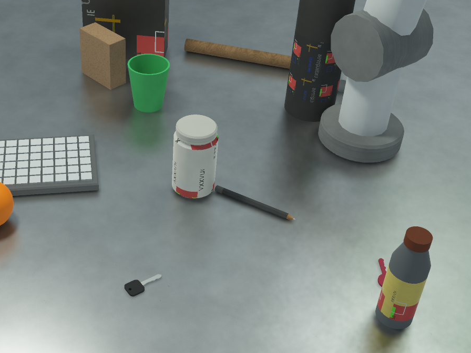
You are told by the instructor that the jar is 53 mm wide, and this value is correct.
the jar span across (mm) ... 53
